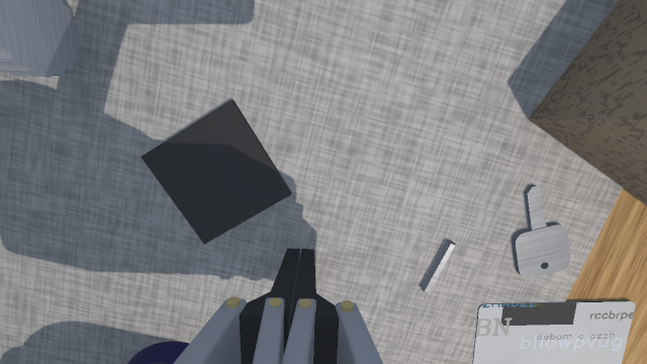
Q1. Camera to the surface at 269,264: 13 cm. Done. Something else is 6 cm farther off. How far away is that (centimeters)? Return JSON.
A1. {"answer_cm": 19}

